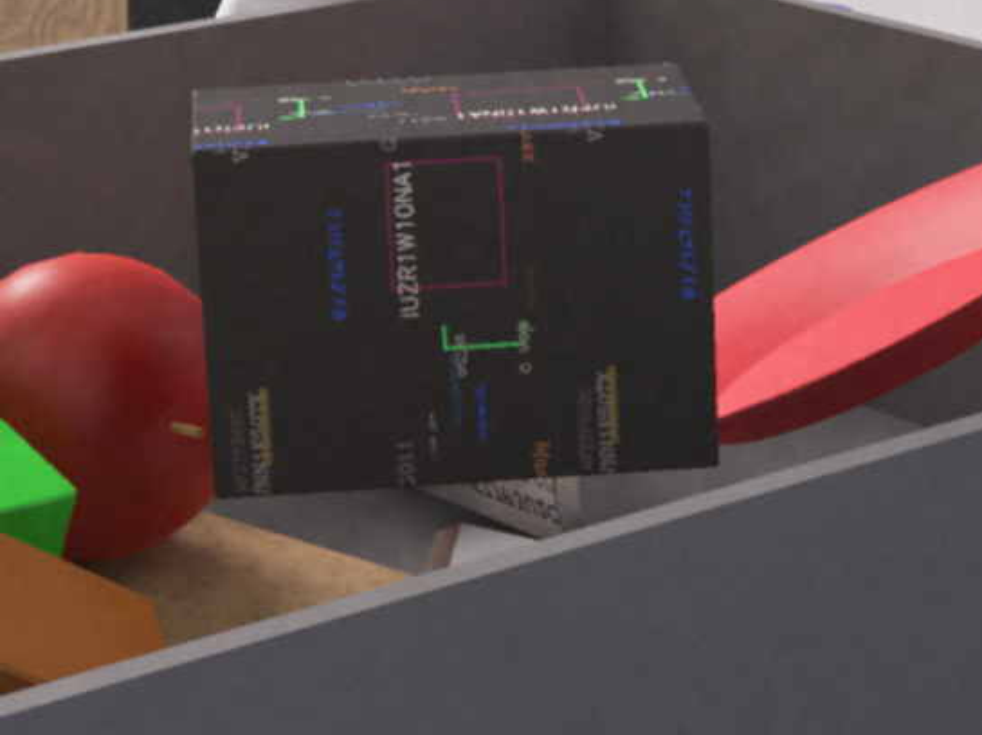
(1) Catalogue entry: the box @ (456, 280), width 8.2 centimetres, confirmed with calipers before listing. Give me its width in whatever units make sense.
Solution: 8.2 centimetres
